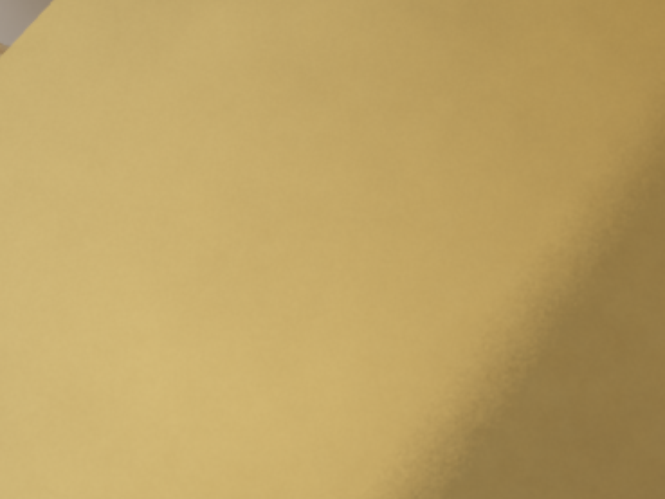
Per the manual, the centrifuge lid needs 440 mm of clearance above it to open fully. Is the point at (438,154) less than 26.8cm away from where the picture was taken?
Yep.
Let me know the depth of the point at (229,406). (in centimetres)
21.3cm.
